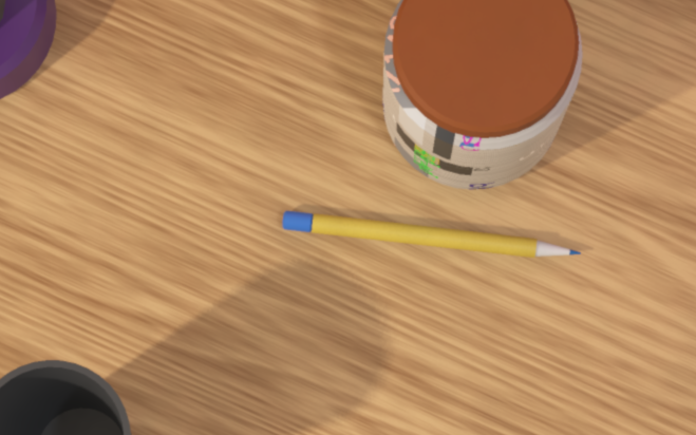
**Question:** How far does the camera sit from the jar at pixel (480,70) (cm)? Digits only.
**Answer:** 78.9

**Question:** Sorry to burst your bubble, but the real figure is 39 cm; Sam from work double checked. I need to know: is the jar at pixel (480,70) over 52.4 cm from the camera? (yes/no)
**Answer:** no

